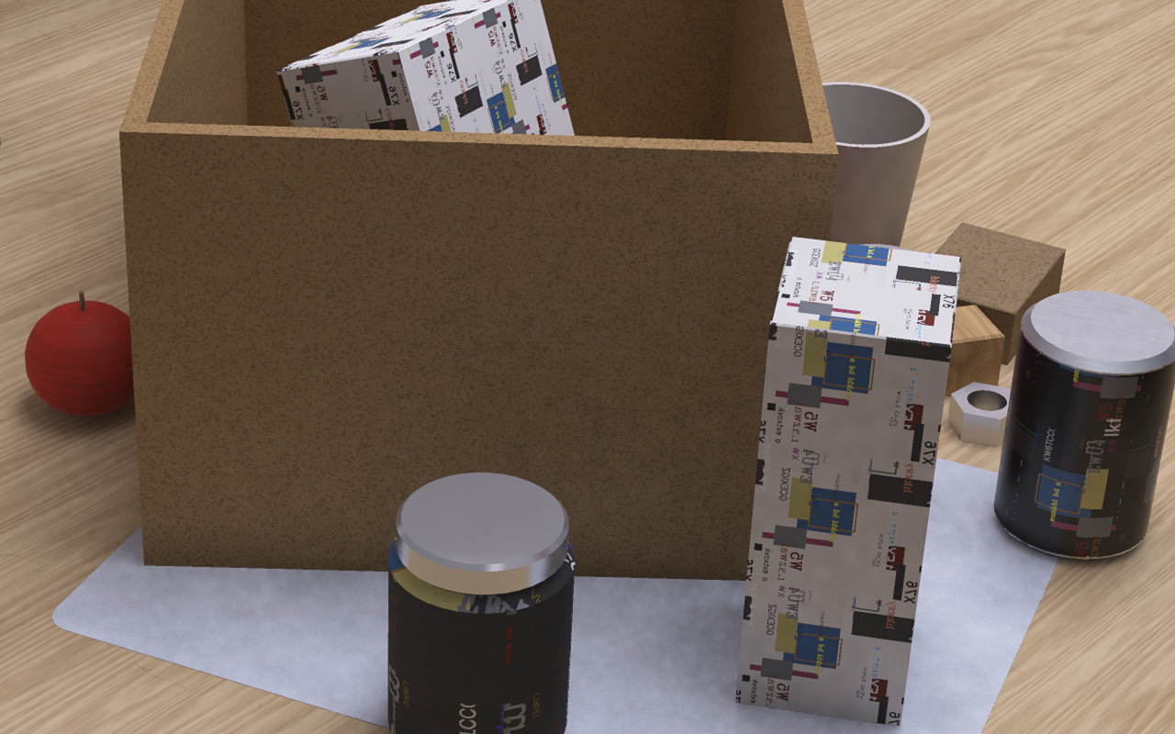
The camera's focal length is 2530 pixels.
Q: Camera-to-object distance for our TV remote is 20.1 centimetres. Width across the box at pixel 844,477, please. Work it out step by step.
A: Depth ≈ 102.4 cm
Edges: (757, 468), (930, 491)
Apparent span = √((930 - 757)² + (491 - 468)²) = 175 px
Physical span = depth · apparent span / focal length = 102.4 · 175 / 2530 = 7.1 cm
